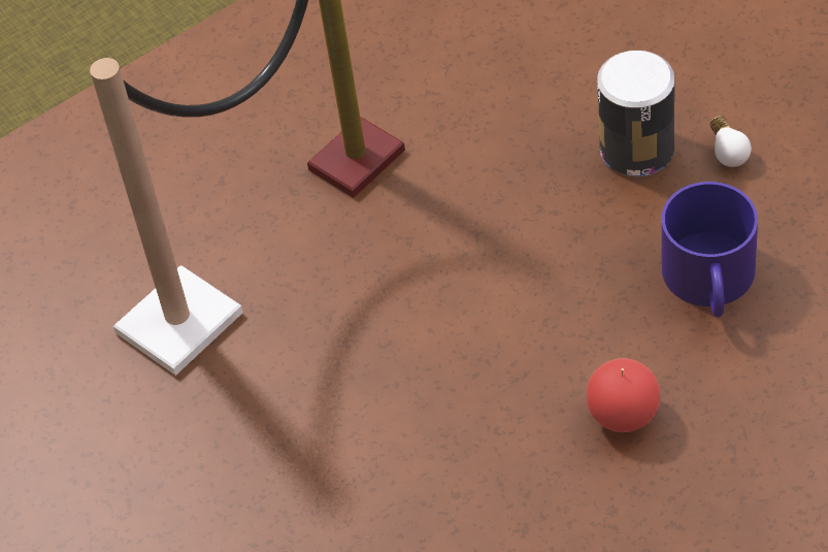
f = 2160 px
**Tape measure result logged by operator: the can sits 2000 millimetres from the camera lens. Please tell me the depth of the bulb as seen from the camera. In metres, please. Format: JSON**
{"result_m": 2.05}

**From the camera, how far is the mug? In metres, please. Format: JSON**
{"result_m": 2.01}

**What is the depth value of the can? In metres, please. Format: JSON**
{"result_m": 2}

